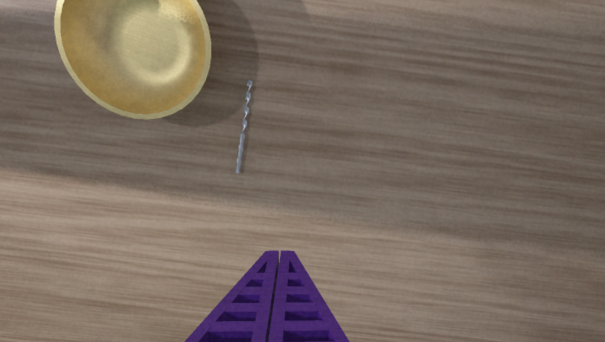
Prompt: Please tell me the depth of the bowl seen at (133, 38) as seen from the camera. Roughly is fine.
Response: 9 in

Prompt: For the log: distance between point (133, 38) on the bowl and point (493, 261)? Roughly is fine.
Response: 11 in

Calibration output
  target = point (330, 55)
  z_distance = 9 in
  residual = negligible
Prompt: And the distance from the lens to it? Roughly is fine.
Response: 9 in

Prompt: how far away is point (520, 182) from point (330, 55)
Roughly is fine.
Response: 6 in

